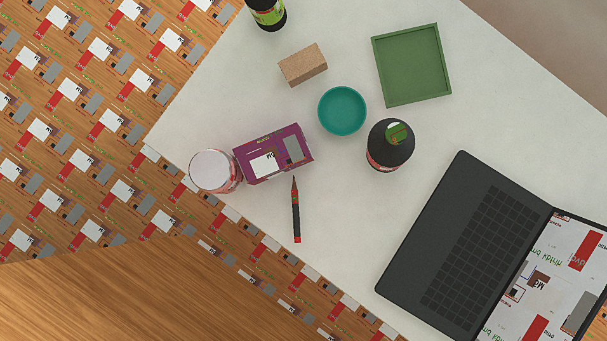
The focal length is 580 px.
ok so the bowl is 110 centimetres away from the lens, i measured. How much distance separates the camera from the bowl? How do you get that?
Distance ≈ 110.0 cm (given)
So the depth is 110.0 cm.
